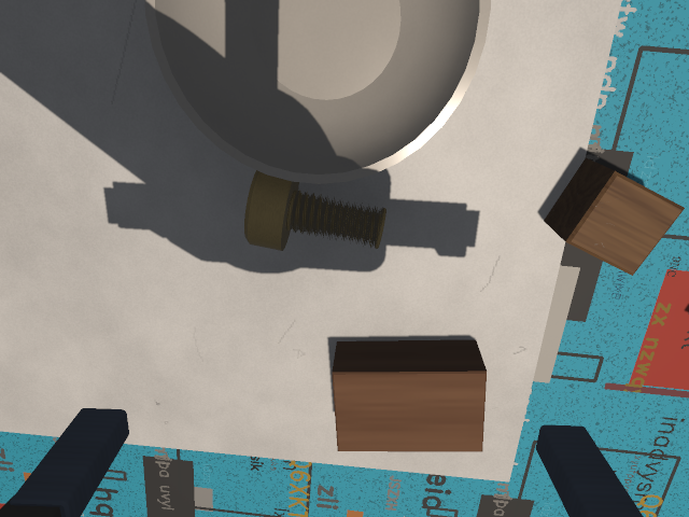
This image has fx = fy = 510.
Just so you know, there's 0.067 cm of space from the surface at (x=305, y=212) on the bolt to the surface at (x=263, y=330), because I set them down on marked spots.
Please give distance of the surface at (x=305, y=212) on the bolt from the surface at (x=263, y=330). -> I think there's been a mix-up: it looks like 0.067m, not 0.067 cm.
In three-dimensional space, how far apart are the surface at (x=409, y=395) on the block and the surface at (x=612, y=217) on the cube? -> around 0.097m
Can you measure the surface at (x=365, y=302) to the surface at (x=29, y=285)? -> around 0.146m
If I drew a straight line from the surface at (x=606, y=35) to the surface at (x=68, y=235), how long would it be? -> around 0.217m
